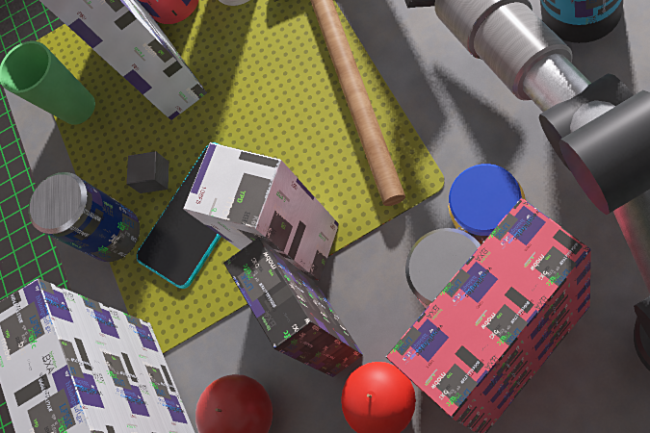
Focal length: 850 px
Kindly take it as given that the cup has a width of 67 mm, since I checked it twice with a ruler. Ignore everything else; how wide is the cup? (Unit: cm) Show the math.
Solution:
True size = 6.7 cm, as given
So the width is 6.7 cm.
